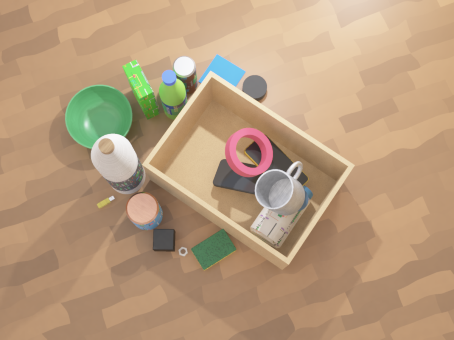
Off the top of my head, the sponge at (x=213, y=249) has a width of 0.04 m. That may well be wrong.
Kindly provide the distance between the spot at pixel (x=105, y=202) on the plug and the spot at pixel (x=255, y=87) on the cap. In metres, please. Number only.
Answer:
0.45
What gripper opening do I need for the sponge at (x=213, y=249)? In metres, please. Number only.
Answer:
0.06
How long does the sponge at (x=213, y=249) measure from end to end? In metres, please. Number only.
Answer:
0.09
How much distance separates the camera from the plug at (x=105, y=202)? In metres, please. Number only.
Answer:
1.66
